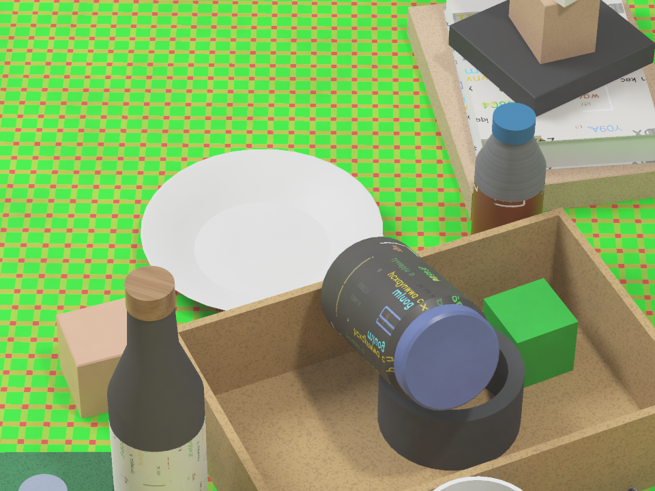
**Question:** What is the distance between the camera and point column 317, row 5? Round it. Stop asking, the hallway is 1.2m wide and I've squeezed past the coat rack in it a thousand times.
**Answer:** 2.1m

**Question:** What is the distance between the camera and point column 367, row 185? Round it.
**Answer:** 1.9m

